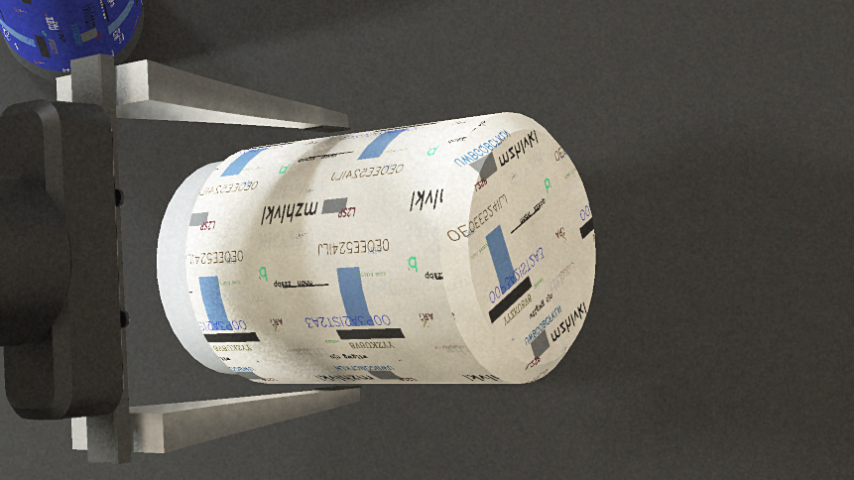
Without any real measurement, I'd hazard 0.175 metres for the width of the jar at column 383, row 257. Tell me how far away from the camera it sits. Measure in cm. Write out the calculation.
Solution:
Actual size: about 8.3 cm
Edge pixels: (376, 130), (376, 383)
Apparent size = 383 - 130 = 253 px
Focal length: about 1550 px
Depth = focal length * actual size / apparent size = 1550 * 8.3 / 253 = 50.8 cm
